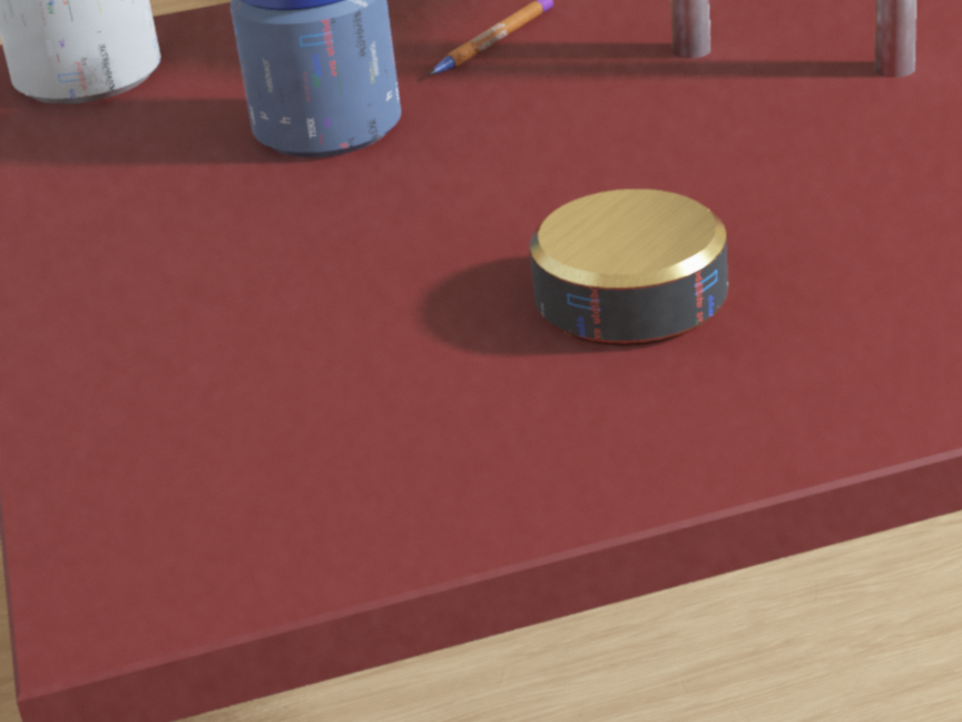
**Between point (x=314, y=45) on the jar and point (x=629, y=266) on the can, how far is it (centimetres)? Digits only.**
24.8

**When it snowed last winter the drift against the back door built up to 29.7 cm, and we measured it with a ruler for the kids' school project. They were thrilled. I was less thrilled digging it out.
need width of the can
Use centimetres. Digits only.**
8.2

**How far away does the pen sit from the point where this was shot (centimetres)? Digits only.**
107.3

